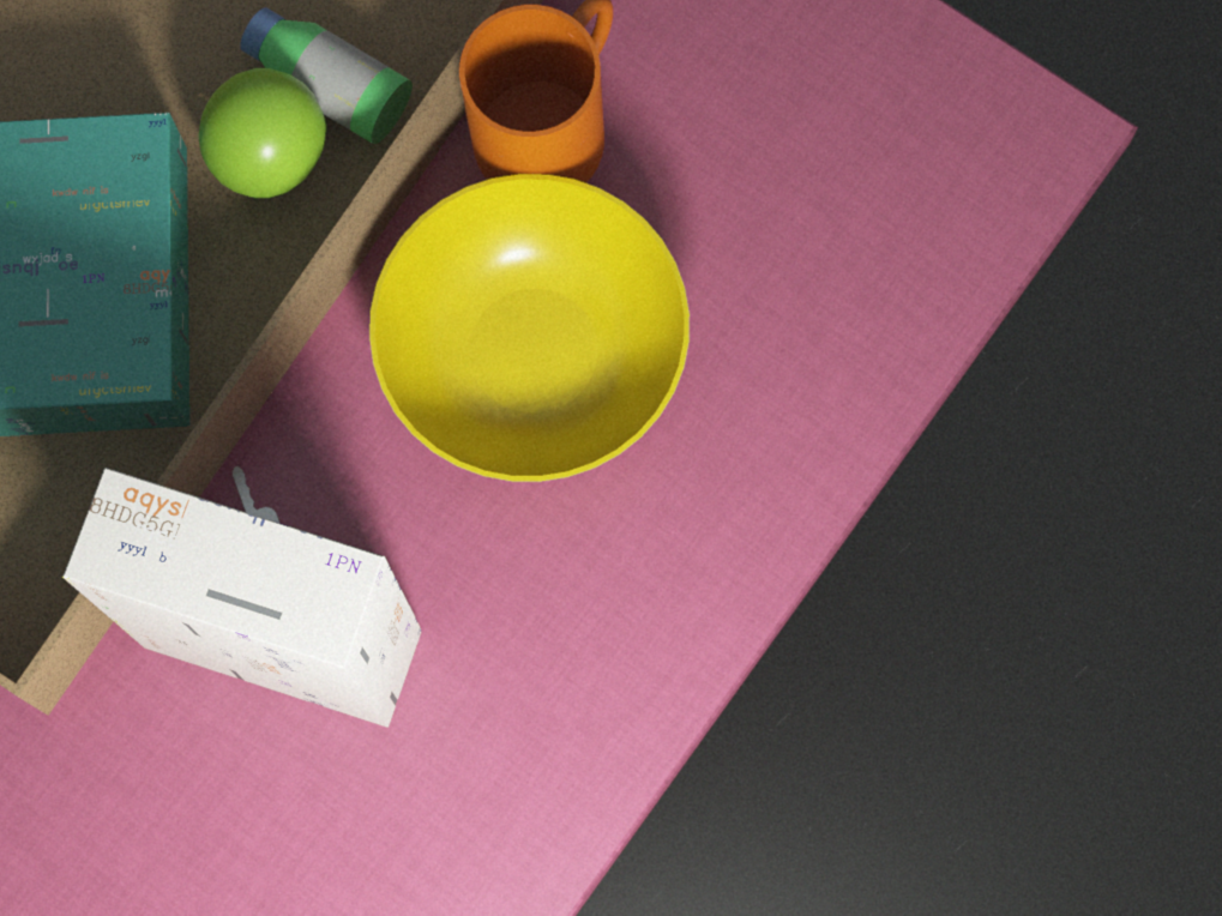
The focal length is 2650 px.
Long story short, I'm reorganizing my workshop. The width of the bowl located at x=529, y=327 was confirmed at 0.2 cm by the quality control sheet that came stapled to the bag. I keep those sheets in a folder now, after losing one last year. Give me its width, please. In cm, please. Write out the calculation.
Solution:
0.2 cm can't be right, so I'll go by the picture.
Distance from the camera ≈ 152.4 cm
Opposite edges: (371, 328), (688, 328)
Size in pixels = 688 - 371 = 317 px
Real size = distance from the camera × size in pixels / focal length = 152.4 × 317 / 2650 = 18.2 cm
